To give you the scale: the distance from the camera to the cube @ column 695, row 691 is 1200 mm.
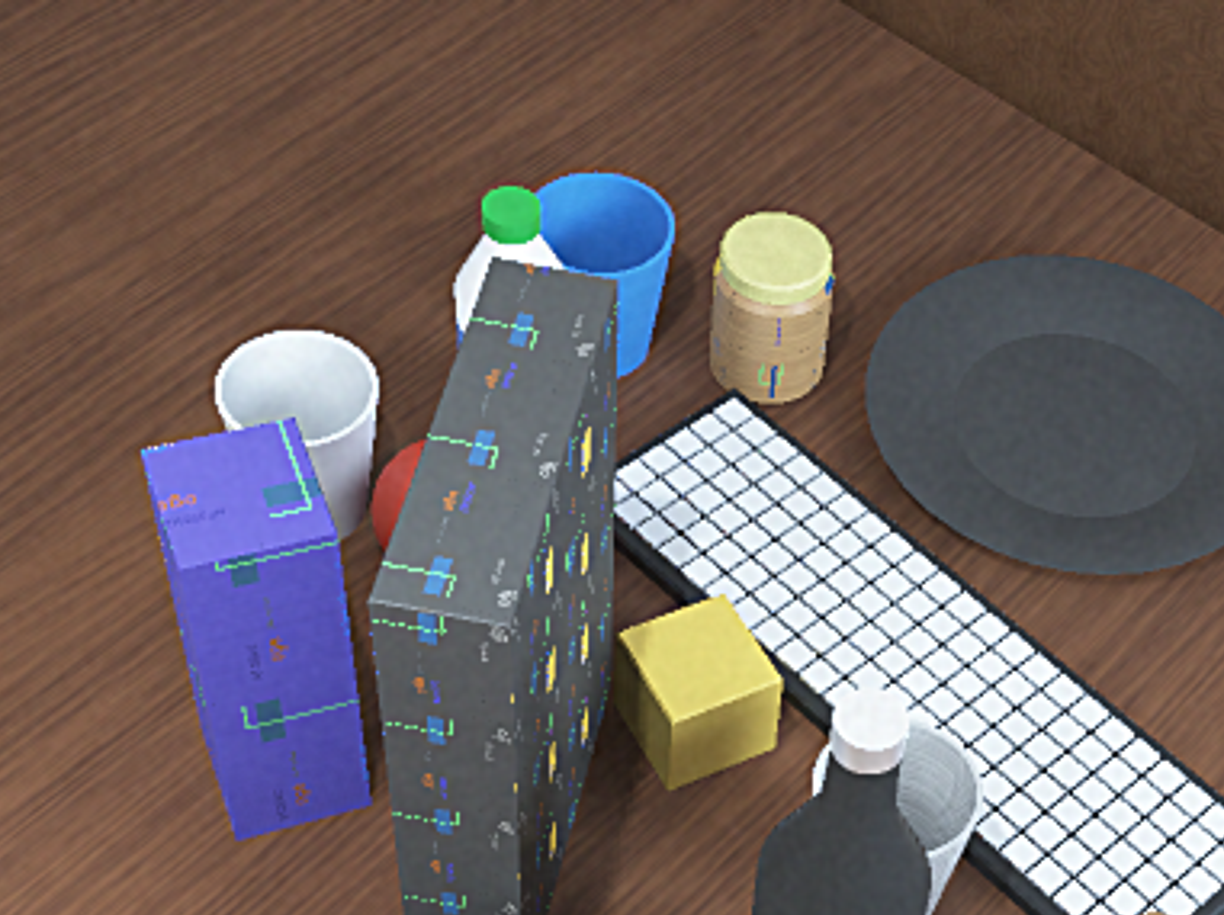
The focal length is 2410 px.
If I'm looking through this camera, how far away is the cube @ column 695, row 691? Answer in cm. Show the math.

Distance from the camera: about 120.0 cm (your figure)
There's nothing to calculate: the depth is 120.0 cm.
